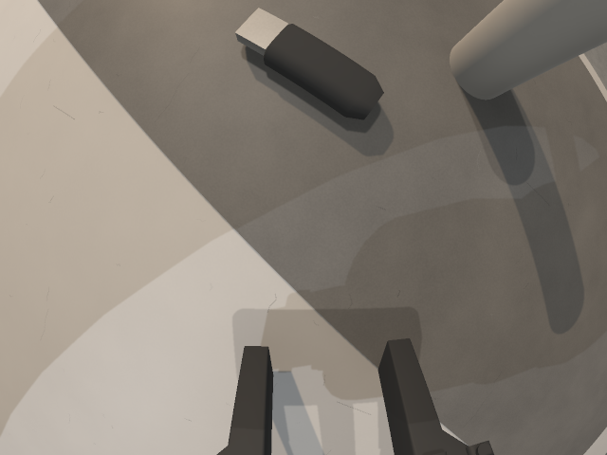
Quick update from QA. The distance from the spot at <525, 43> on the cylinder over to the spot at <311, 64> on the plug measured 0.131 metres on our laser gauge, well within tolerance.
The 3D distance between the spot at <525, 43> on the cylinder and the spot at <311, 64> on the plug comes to 0.131 metres.
